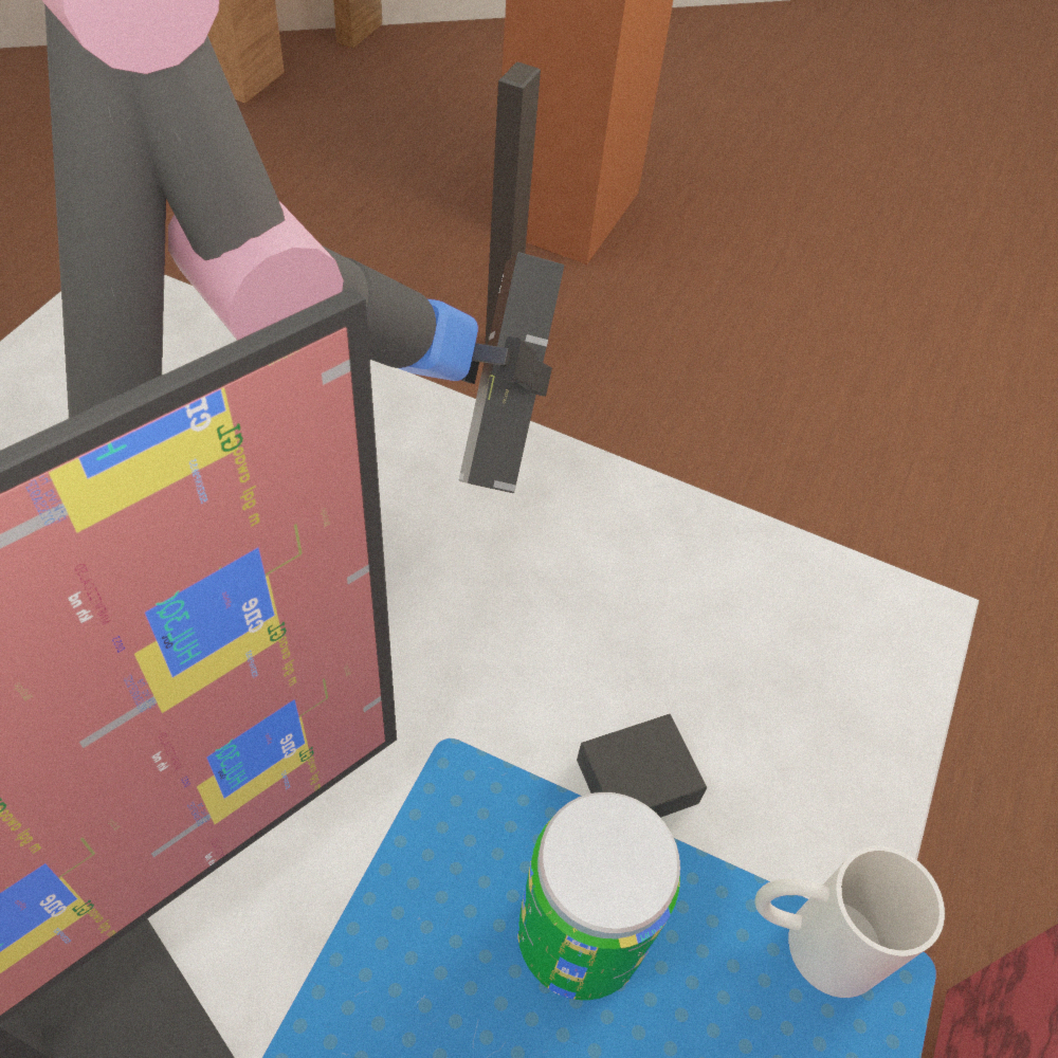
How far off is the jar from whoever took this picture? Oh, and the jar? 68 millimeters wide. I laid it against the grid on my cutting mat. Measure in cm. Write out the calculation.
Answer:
Physical span = 6.8 cm (your figure)
Opposite edges: (526, 881), (671, 912)
Apparent span = sqrt((671 - 526)^2 + (912 - 881)^2) = 148 px
Focal length ≈ 1020 px
Distance from the camera = focal length * physical span / apparent span = 1020 * 6.8 / 148 = 46.9 cm
